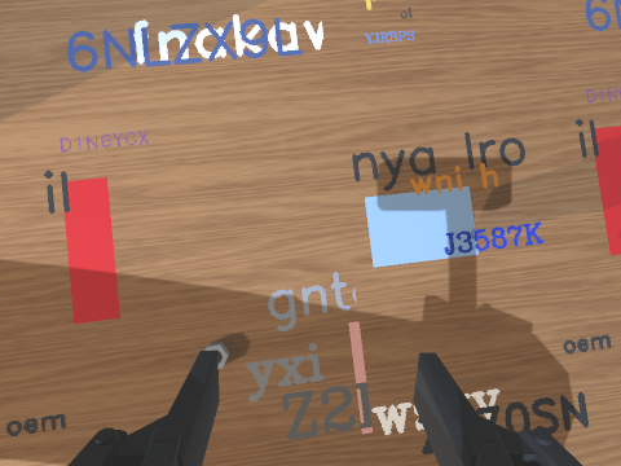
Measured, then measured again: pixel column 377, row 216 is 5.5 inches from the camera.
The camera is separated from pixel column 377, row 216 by 5.5 inches.
